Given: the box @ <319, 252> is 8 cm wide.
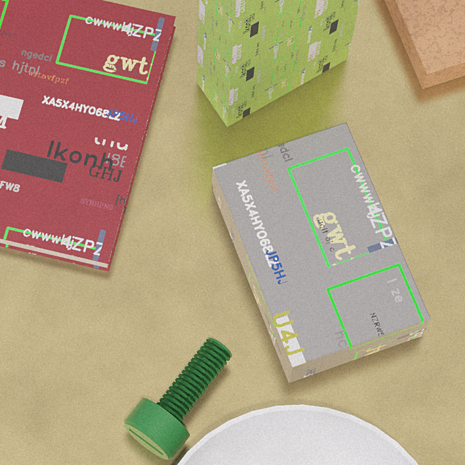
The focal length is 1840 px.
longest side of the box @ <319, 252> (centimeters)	12
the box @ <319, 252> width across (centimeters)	8
